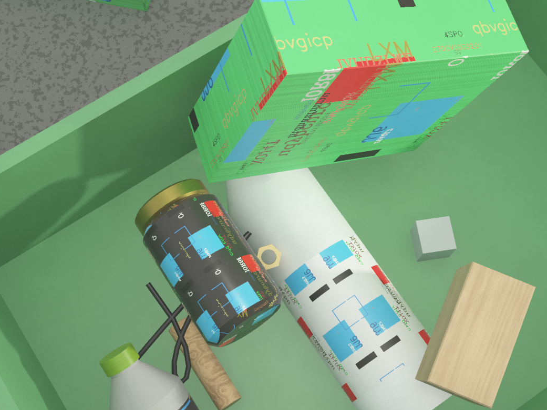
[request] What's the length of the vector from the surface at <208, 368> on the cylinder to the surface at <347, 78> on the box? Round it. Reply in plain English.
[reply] Around 30 cm, point to point.
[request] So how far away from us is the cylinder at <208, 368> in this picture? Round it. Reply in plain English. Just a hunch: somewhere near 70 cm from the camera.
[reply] It's 71 cm away.
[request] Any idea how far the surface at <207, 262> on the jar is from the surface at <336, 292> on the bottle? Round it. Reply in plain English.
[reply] They're about 12 cm apart.
